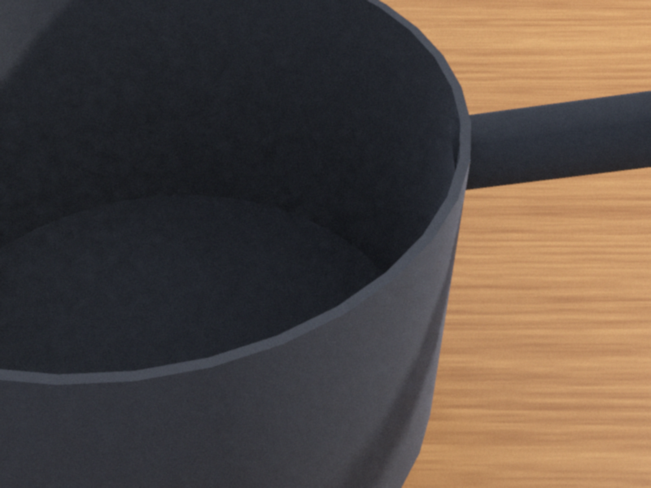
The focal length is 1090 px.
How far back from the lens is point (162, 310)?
16.2 inches

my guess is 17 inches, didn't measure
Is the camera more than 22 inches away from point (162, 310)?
No

